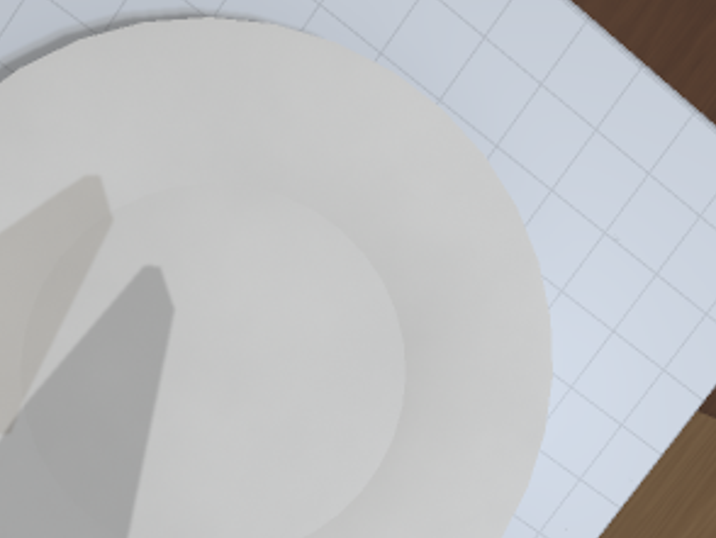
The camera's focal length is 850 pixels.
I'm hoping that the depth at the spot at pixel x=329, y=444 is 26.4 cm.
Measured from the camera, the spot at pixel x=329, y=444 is 28.8 cm away.
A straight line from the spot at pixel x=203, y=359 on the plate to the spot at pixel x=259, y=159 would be 6.8 cm long.
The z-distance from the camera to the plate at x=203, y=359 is 27.8 cm.
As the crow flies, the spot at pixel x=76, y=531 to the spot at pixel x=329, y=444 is 9.1 cm.
